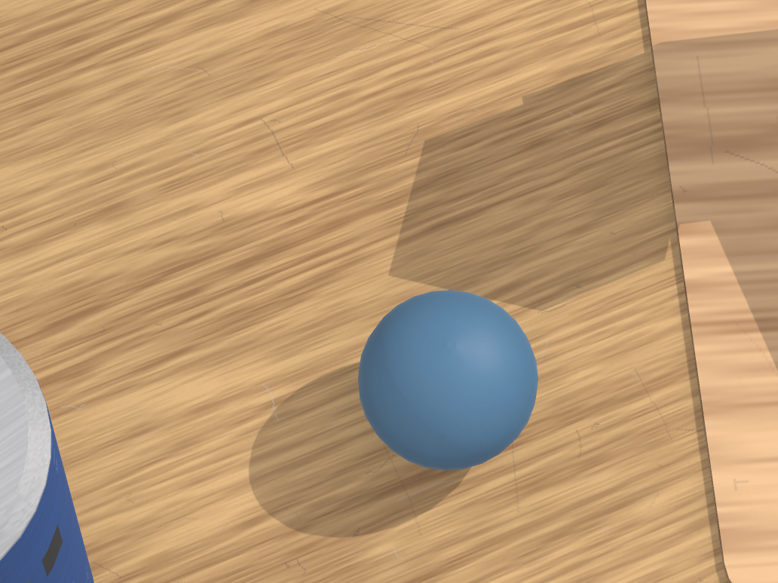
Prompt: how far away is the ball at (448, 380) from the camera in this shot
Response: 60.3cm.

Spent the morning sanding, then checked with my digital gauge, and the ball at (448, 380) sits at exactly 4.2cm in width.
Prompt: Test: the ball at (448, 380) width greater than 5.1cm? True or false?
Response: False.

